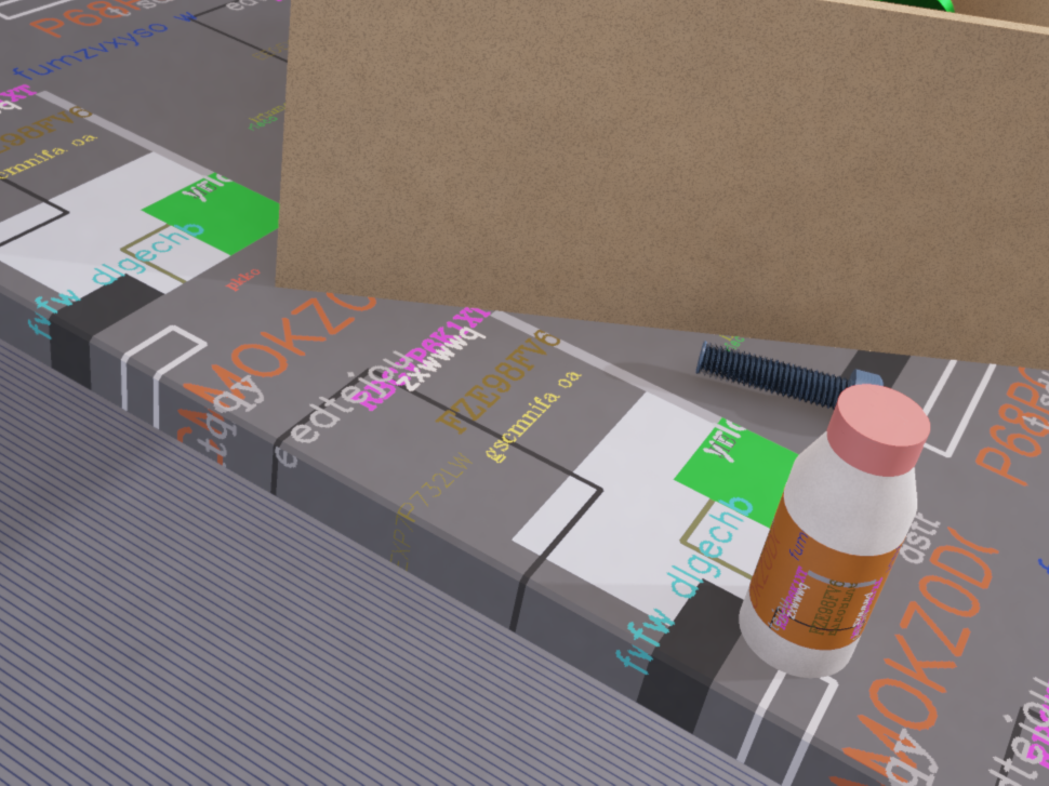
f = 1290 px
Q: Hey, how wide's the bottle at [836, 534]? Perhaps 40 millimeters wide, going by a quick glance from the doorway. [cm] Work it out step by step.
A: Distance: about 42.7 cm
Edges: (777, 506), (897, 554)
Apparent span = sqrt((897 - 777)^2 + (554 - 506)^2) = 129 px
Actual span = distance * apparent span / focal length = 42.7 * 129 / 1290 = 4.3 cm
